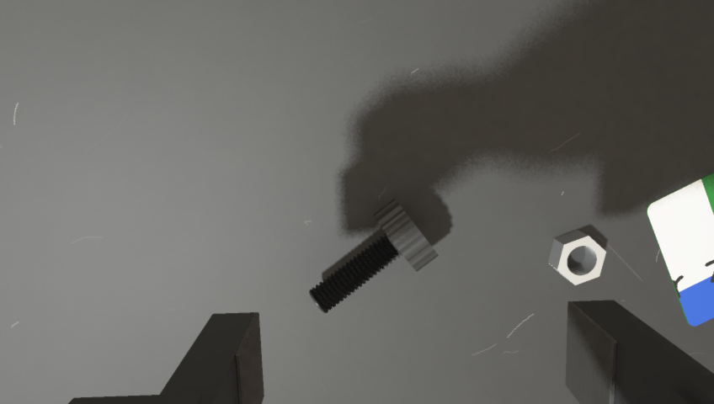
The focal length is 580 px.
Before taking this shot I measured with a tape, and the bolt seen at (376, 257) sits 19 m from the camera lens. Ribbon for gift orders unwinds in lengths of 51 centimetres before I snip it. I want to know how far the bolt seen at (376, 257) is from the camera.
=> About 19.1 centimetres, going by the photo. Is 19 m a typo?
